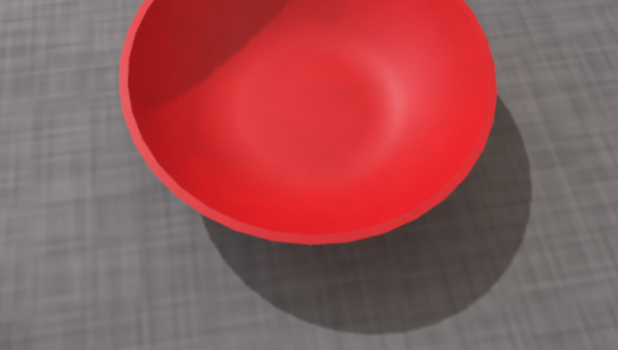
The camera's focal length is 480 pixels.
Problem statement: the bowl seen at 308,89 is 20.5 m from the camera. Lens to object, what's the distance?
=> Roughly 20.5 cm. The 20.5 m figure must have the wrong number or unit.
